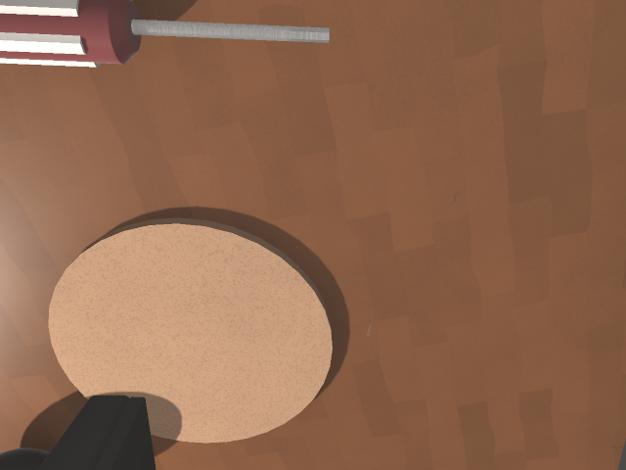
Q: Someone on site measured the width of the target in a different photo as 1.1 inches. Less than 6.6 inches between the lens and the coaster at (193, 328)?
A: no
